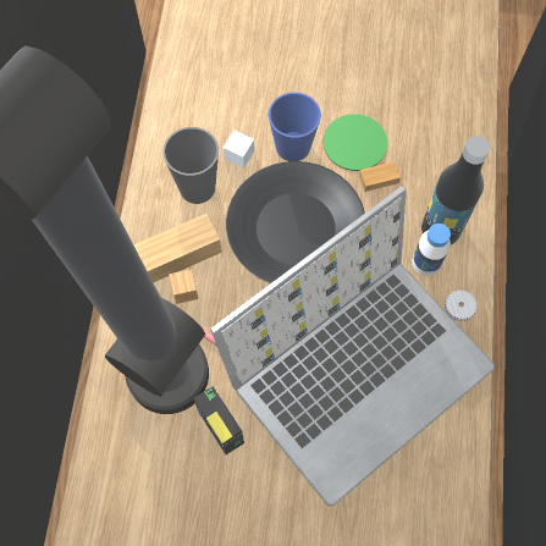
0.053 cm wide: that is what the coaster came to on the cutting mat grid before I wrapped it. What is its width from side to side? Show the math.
0.053 cm can't be right, so I'll go by the picture.
Depth ≈ 126.5 cm
Edge pixels: (324, 142), (386, 142)
Apparent size = 386 - 324 = 62 px
Focal length ≈ 820 px
Physical size = depth * apparent size / focal length = 126.5 * 62 / 820 = 9.6 cm
